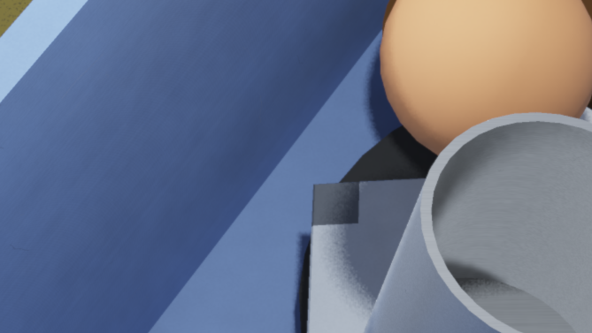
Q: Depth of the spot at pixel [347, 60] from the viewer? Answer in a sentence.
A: Relative to the camera, the spot at pixel [347, 60] sits at a depth of 87 cm.
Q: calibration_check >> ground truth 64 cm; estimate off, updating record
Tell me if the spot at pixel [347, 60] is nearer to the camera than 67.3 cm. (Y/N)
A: Y
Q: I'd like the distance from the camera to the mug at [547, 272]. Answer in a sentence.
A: Seen from the camera, the mug at [547, 272] lies at a depth of 49.6 cm.
